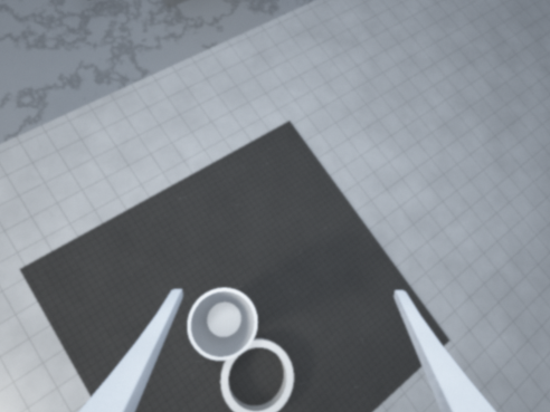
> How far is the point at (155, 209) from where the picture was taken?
50.8 centimeters.
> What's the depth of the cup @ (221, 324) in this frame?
47.1 centimeters.
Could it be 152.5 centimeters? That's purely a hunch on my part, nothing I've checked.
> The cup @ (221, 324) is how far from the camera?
47.1 centimeters.
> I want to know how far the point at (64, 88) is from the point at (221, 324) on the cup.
149.4 centimeters.
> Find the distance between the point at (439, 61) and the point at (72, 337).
76.6 centimeters.
